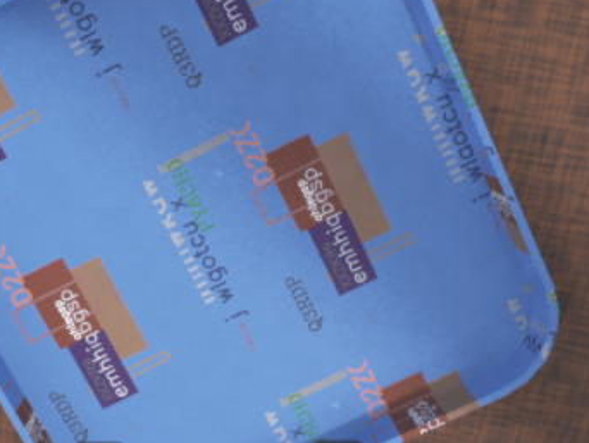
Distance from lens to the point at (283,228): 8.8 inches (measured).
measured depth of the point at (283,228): 8.8 inches
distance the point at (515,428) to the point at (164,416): 4.5 inches
